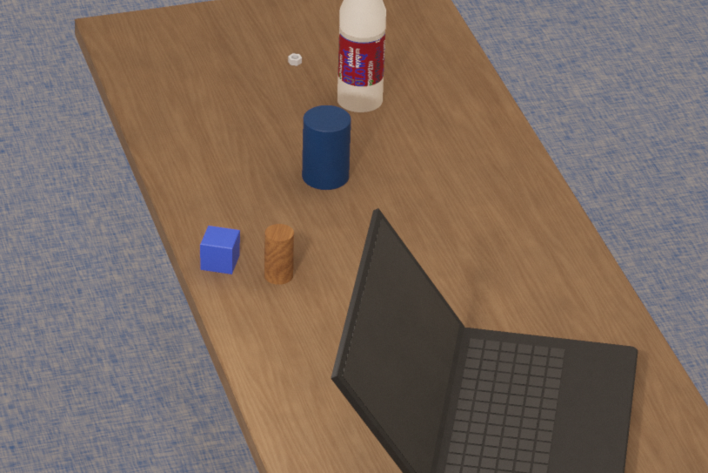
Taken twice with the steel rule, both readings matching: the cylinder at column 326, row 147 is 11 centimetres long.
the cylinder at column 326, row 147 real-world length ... 11 centimetres.
